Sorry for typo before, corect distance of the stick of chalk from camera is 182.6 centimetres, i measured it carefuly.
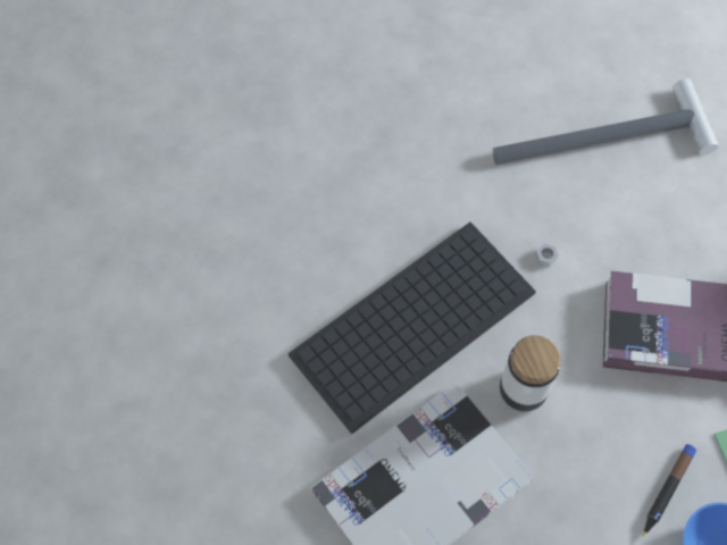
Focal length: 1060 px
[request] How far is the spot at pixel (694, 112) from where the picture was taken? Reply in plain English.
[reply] 145.3 centimetres from the camera.
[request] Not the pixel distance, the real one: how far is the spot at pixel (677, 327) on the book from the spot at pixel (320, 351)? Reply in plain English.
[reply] About 44.5 centimetres.
